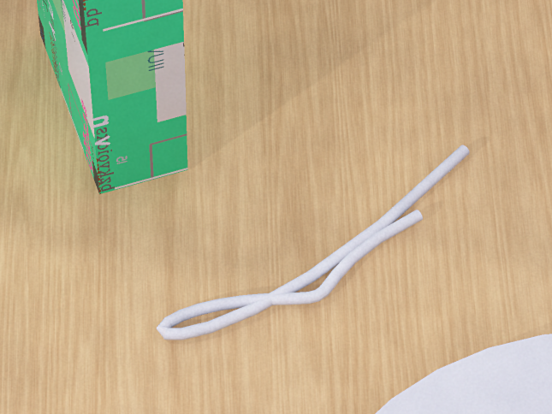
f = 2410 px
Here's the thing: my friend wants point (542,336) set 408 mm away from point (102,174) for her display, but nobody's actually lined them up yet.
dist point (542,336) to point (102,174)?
about 182 mm
